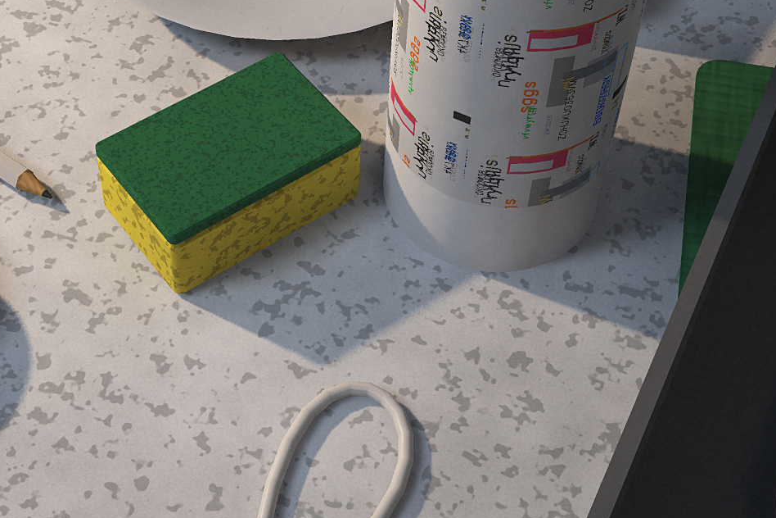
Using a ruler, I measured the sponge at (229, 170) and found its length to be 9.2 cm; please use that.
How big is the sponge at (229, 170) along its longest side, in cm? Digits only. 9.2
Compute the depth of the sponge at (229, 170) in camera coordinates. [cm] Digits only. 55.2
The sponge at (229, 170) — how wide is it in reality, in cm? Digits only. 6.4
